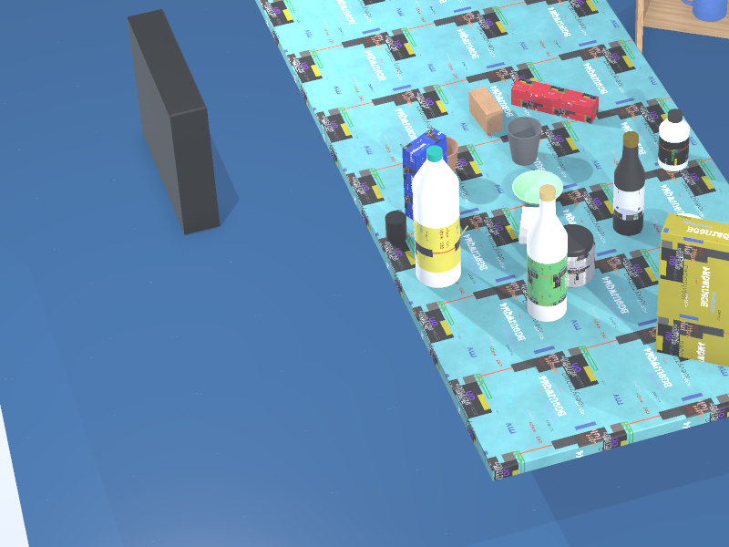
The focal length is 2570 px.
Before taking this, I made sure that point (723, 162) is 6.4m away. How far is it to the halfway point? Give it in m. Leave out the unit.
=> 3.2
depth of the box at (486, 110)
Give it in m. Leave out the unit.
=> 5.25
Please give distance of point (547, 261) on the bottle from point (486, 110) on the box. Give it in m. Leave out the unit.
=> 0.58
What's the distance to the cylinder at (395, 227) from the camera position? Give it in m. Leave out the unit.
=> 5.02
